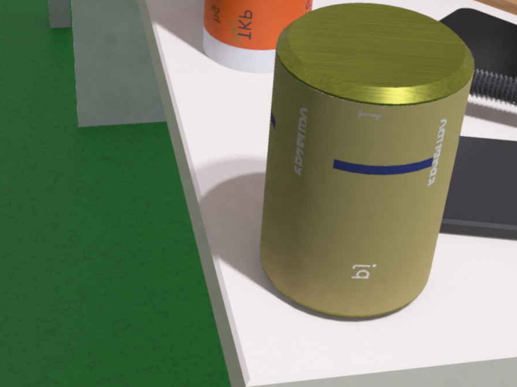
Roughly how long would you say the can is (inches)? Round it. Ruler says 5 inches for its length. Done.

5

